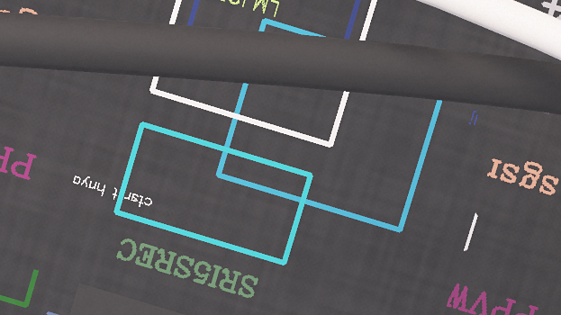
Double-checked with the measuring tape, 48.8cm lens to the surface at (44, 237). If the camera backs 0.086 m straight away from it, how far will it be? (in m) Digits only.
0.574

